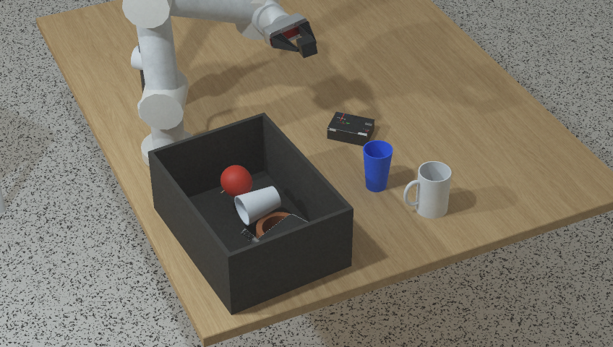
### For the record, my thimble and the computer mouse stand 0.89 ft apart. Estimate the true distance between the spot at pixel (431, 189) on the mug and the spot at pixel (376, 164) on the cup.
Approximately 0.5 ft

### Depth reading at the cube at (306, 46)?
Approximately 8.5 ft

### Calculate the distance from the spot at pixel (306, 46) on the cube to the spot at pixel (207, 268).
Approximately 1.8 ft

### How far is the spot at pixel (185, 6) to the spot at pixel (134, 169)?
Approximately 1.5 ft

